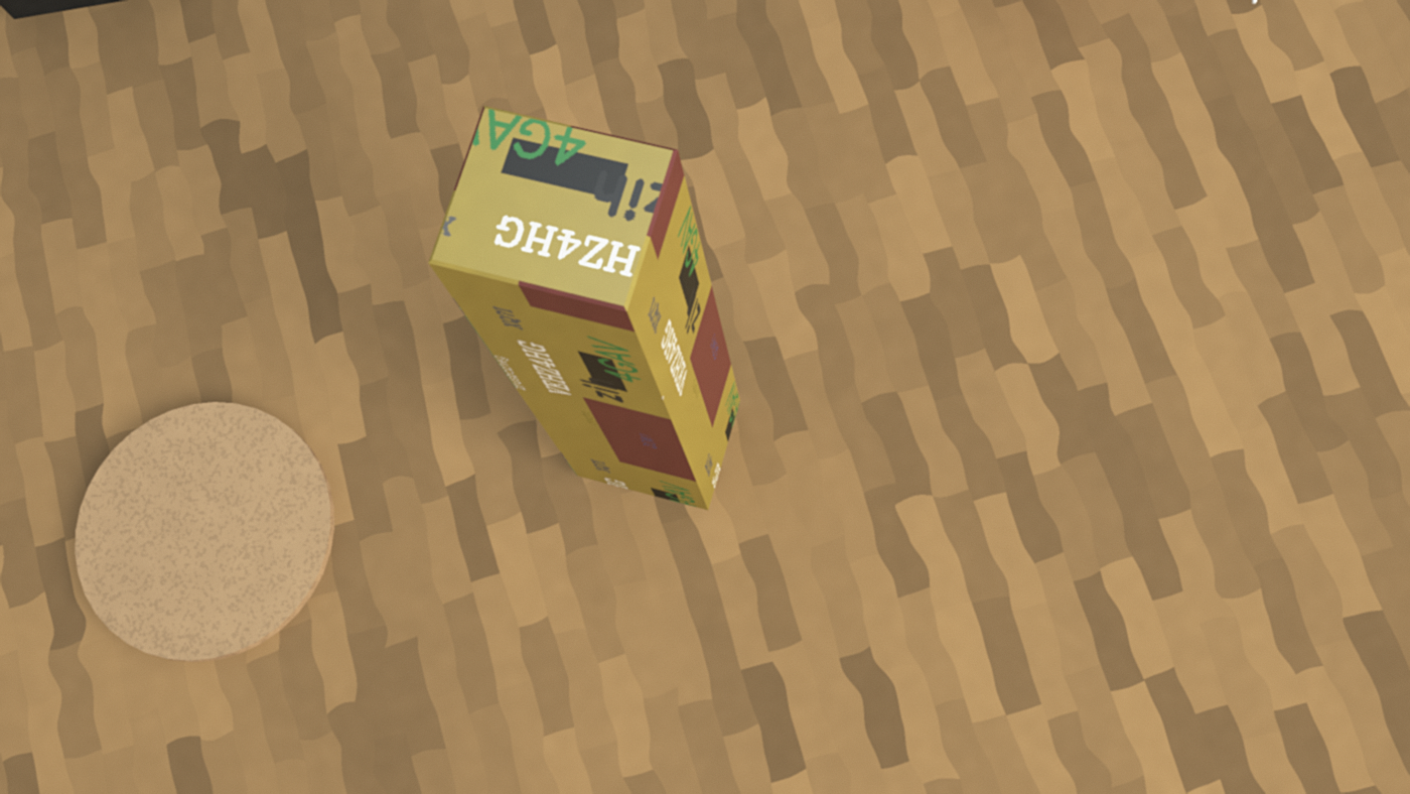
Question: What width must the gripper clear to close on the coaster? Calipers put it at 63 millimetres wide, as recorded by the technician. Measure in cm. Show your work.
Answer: Actual size ≈ 6.3 cm (as stated)
Answer: 6.3 cm
